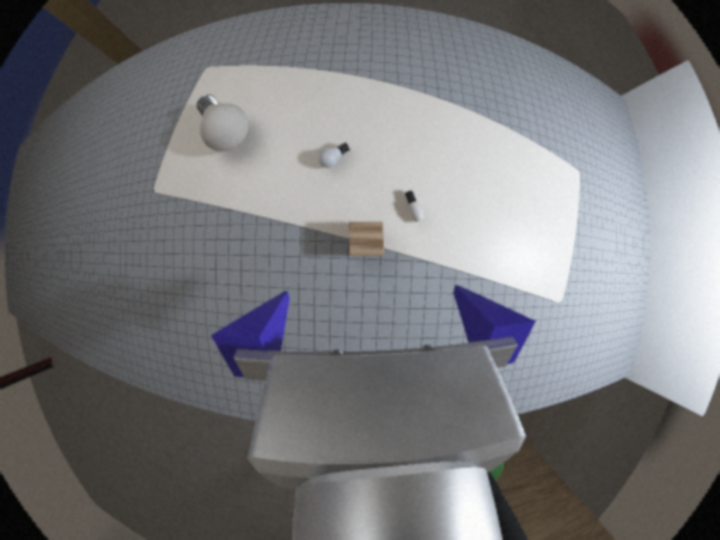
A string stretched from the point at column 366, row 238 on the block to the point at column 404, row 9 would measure 391 mm.
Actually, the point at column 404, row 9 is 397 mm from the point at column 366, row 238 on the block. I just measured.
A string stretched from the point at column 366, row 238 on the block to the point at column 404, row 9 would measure 397 mm.
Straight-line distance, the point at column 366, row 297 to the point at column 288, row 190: 147 mm.
